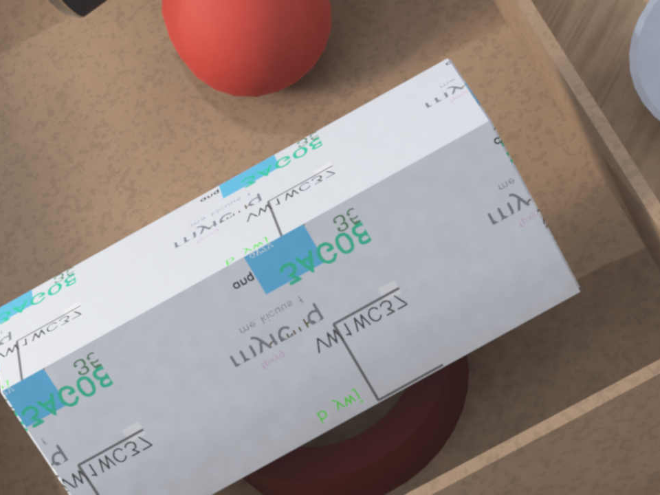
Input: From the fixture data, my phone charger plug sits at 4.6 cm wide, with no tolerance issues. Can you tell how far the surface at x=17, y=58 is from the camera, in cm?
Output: 116.3
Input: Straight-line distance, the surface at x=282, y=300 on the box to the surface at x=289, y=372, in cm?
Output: 2.9
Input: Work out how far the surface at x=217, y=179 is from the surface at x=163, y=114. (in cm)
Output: 4.8
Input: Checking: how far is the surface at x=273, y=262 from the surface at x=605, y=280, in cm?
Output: 16.1
